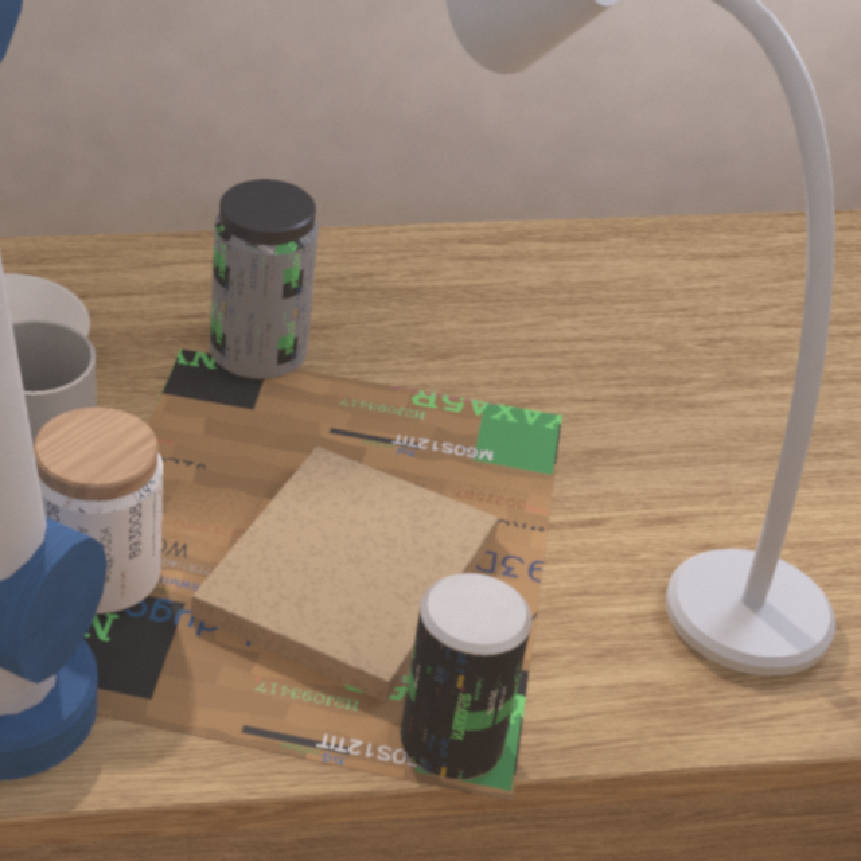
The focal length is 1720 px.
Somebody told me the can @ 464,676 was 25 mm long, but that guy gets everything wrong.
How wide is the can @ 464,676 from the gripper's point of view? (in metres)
0.063 m
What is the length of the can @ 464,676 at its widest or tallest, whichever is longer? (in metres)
0.132 m
